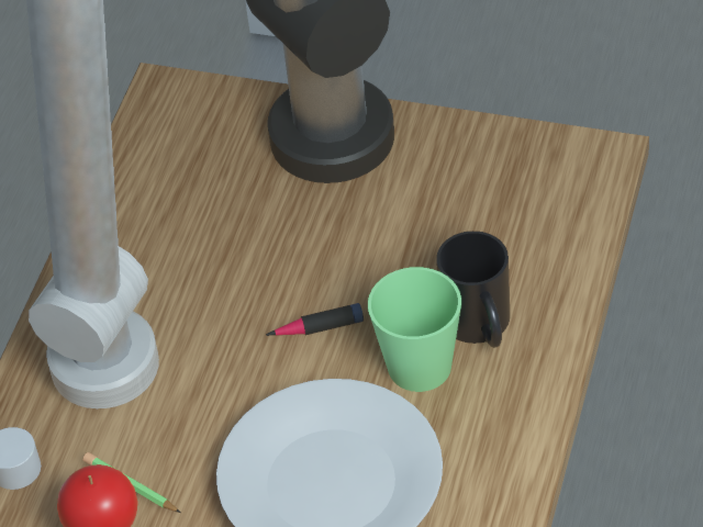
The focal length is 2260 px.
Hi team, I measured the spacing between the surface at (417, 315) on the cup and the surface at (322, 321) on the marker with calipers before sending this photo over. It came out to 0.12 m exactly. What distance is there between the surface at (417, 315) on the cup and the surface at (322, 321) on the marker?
0.12 m

